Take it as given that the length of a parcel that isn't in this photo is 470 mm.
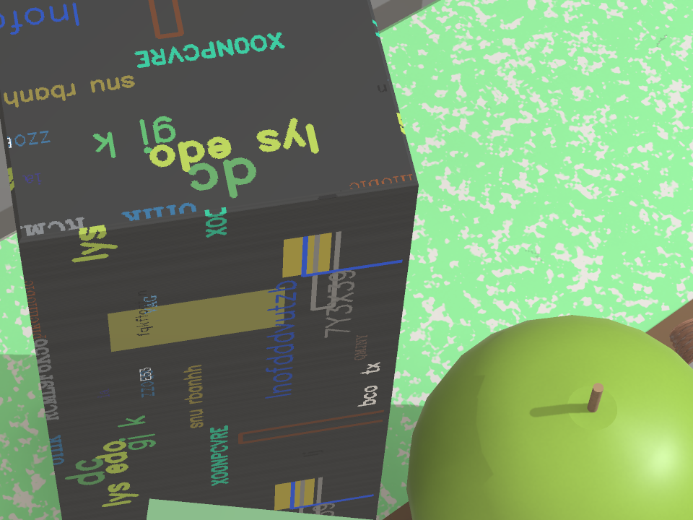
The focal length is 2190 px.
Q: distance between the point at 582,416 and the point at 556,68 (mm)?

180

